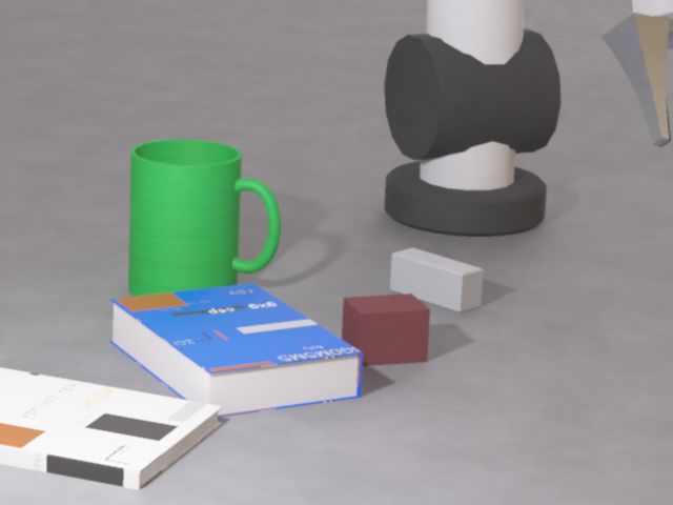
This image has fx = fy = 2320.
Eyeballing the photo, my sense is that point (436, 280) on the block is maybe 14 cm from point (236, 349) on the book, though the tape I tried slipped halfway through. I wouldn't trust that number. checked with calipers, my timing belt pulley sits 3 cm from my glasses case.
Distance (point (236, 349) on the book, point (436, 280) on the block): 27 cm
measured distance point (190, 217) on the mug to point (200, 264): 4 cm
